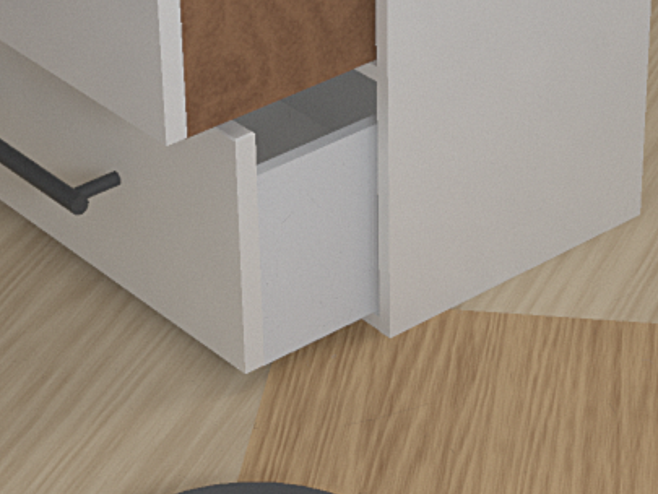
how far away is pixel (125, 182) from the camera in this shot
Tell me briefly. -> Estimated at 1.34 m.
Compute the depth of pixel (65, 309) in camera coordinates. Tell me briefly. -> It's about 1.39 m away.
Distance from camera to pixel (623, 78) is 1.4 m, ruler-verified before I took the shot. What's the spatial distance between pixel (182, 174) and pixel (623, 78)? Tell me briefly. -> It comes to 0.26 m.
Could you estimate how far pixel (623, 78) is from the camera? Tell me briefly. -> That's given as 1.4 m.
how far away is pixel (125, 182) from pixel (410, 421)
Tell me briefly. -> 0.19 m
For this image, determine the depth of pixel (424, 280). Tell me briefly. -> It's 1.36 m away.
